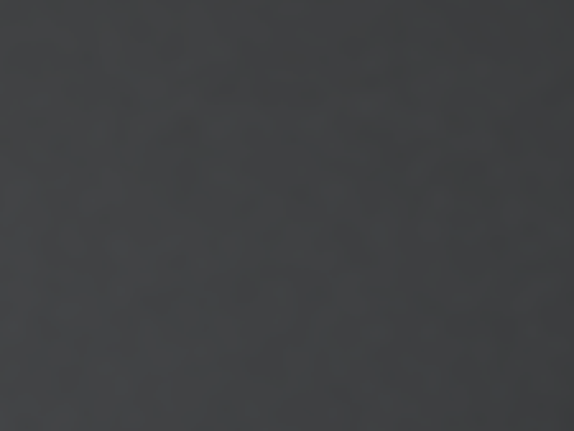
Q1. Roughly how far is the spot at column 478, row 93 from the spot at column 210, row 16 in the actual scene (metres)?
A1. 0.043 meters

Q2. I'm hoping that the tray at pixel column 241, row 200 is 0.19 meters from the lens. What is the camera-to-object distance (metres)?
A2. 0.2 meters

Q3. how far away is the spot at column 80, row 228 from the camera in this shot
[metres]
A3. 0.194 meters

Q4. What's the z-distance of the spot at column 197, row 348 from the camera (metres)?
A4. 0.2 meters

